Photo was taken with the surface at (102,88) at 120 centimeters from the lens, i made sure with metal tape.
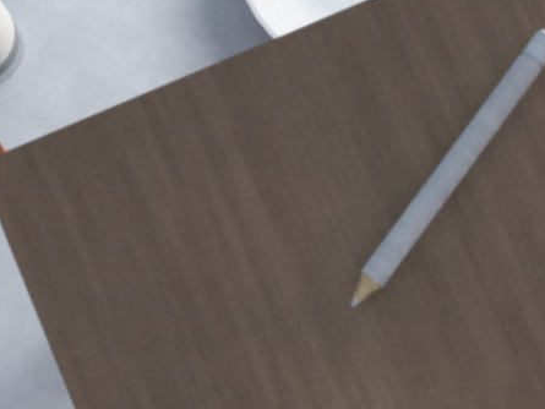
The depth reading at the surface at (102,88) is 120 centimeters.
